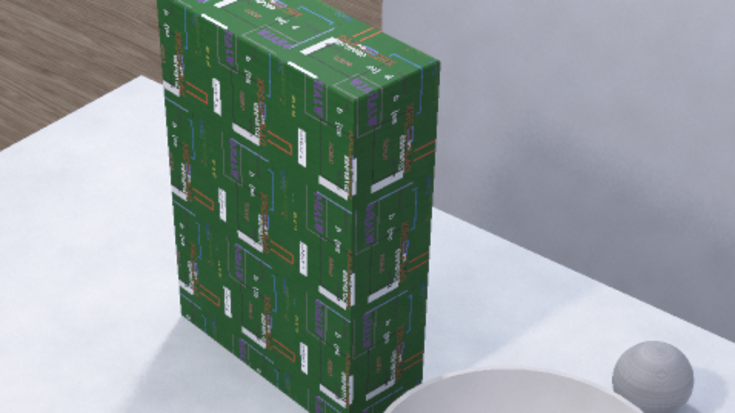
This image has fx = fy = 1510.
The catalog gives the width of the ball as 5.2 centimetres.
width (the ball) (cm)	5.2
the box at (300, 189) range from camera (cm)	95.5
